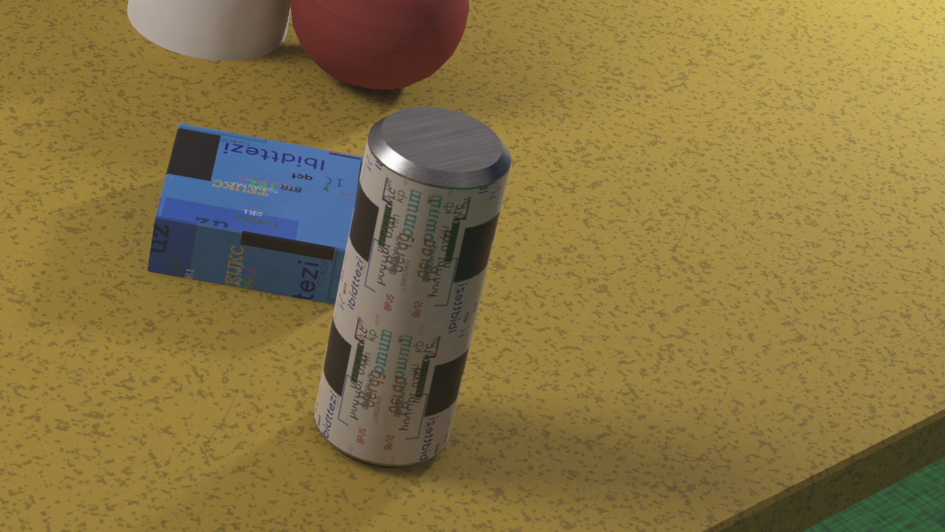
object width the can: 2.1 inches.
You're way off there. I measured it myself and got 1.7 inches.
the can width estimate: 1.7 inches.
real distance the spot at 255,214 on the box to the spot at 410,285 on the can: 4.9 inches.
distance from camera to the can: 34.6 inches.
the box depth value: 38.9 inches.
